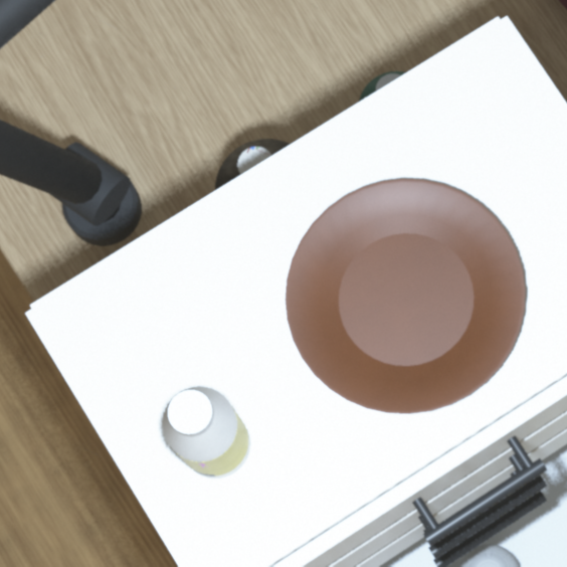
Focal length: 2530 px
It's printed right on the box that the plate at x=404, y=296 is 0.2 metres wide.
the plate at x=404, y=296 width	0.2 metres
